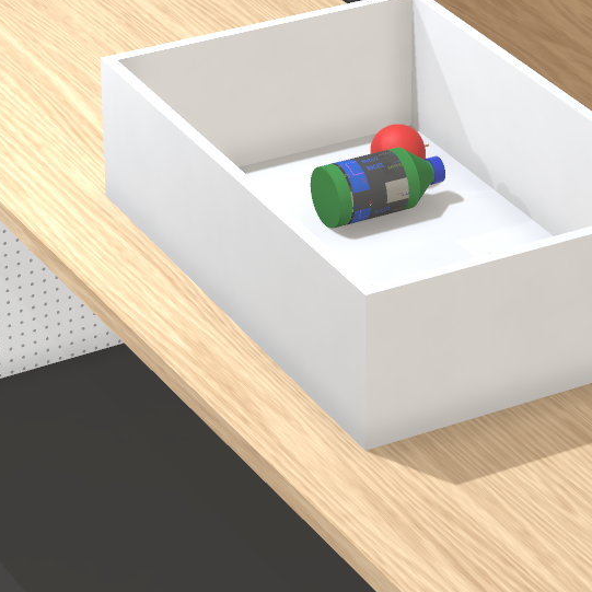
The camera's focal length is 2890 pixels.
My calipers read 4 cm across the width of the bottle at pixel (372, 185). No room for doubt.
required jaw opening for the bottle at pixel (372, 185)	4 cm.
